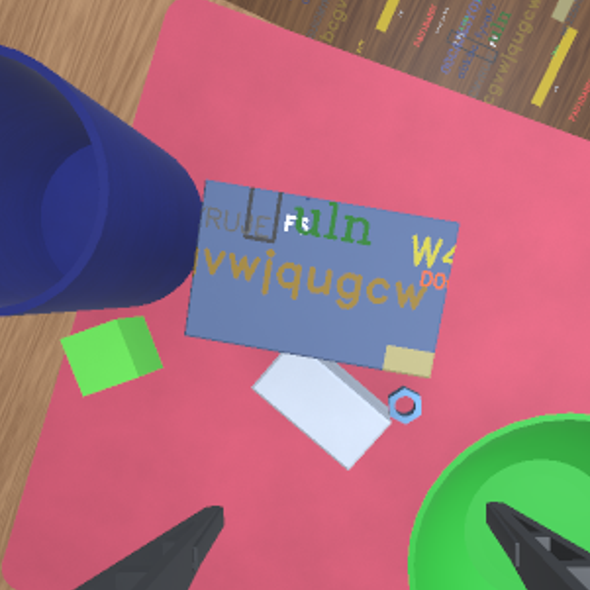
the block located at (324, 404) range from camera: 0.22 metres.
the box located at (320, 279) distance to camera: 0.173 metres.
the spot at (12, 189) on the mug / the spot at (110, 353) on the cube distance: 0.087 metres.
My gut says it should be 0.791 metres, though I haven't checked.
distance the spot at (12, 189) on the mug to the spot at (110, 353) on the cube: 0.087 metres.
